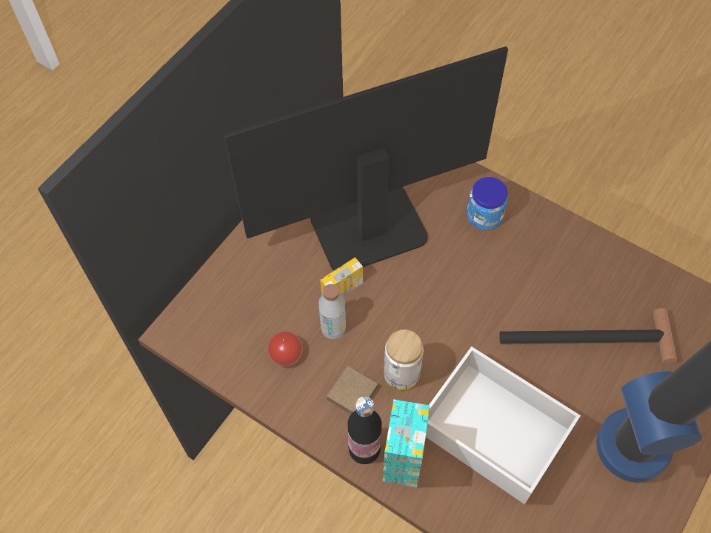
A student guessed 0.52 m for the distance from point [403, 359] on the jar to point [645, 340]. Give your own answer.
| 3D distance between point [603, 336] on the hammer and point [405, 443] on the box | 0.51 m |
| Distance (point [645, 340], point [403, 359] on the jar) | 0.51 m |
